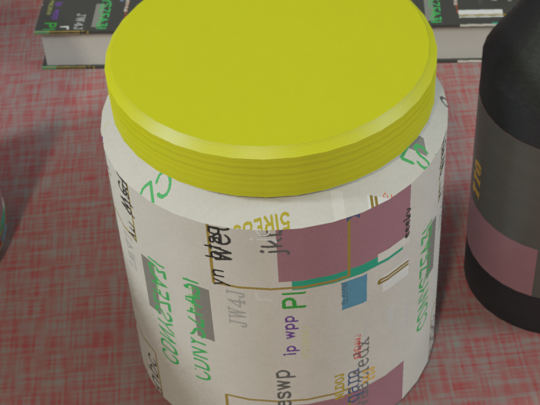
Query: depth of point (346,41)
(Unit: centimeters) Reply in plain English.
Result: Depth: 29.3 cm.
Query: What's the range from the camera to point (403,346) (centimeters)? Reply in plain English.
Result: Close to 32.4 cm.
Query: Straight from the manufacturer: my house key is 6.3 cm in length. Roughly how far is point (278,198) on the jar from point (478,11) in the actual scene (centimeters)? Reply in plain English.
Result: It's about 20.3 cm.
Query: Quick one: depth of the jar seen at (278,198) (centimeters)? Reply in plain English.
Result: 27.7 cm from the camera.
